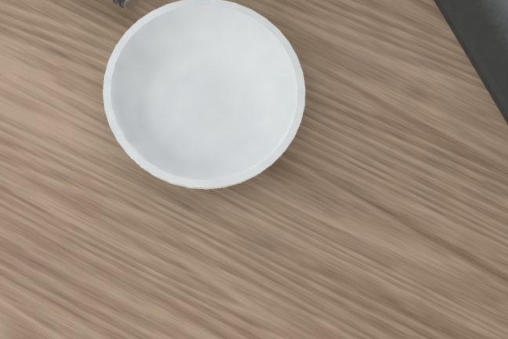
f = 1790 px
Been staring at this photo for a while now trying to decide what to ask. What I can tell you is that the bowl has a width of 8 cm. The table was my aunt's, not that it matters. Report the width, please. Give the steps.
Real span: about 8.0 cm (as stated)
No estimate is needed, so the answer is 8.0 cm.
